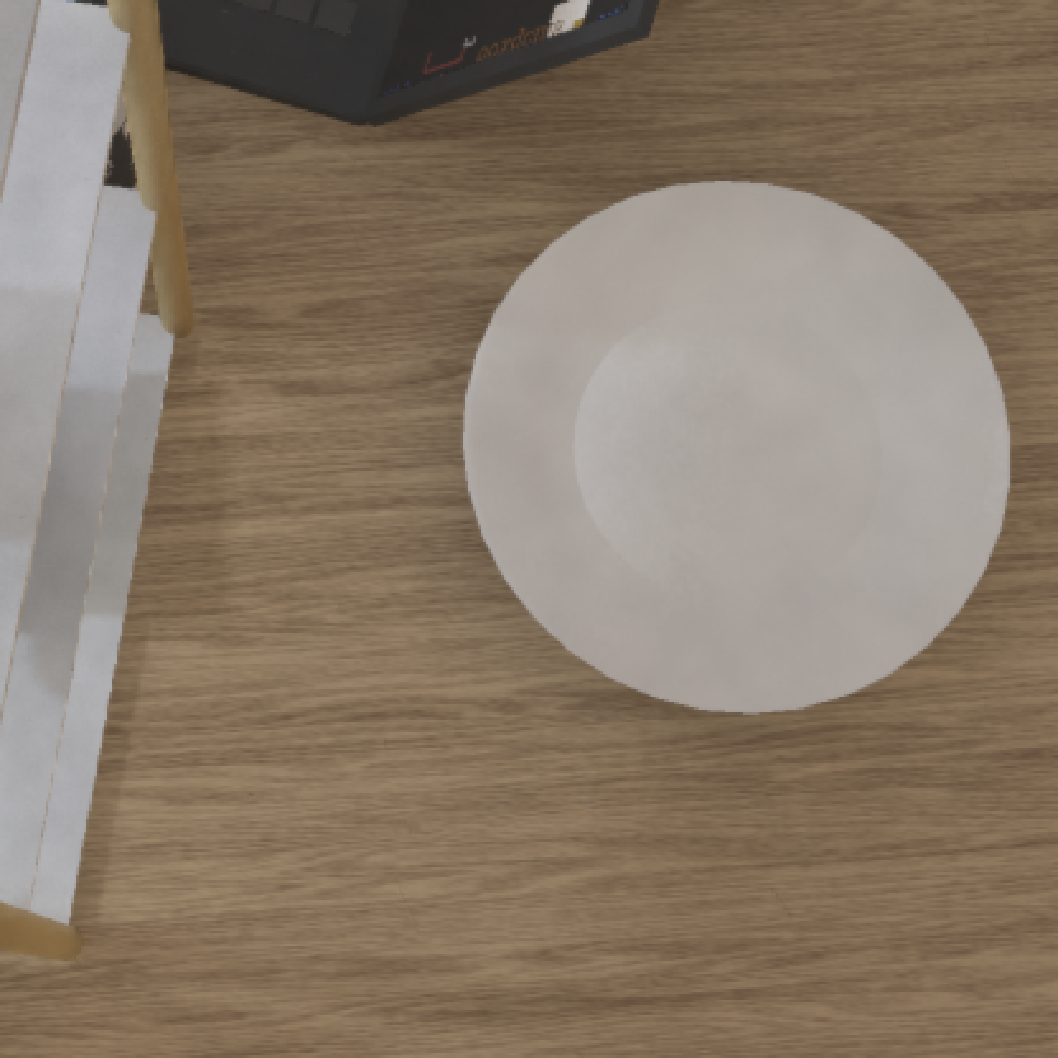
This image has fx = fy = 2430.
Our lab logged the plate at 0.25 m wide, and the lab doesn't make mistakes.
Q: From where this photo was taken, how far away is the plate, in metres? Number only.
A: 1.139
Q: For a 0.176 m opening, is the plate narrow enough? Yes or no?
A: No
